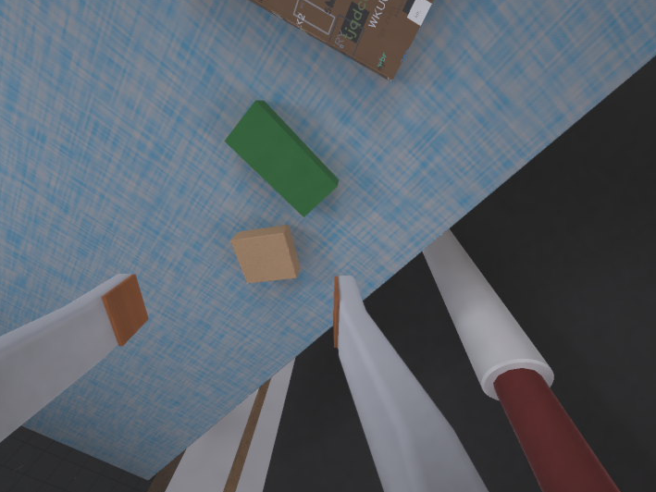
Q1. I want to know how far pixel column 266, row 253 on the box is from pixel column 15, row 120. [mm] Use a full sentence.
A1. Taking depth into account, pixel column 266, row 253 on the box and pixel column 15, row 120 are 300 mm apart.

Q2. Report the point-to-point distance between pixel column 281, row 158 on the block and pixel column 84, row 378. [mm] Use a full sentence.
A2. From pixel column 281, row 158 on the block to pixel column 84, row 378 it is 577 mm.

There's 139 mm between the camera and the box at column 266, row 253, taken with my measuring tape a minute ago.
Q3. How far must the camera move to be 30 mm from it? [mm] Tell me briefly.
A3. Going by the figure you gave, it's 109 mm.

